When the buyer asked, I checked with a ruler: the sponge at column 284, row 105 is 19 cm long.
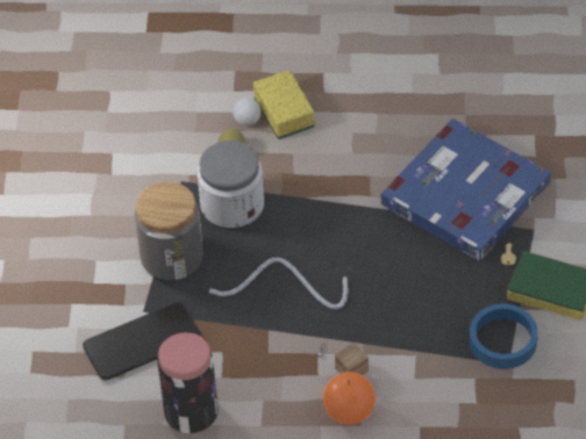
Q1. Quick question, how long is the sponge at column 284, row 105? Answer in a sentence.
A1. The overall length of the sponge at column 284, row 105 works out to 19 cm.

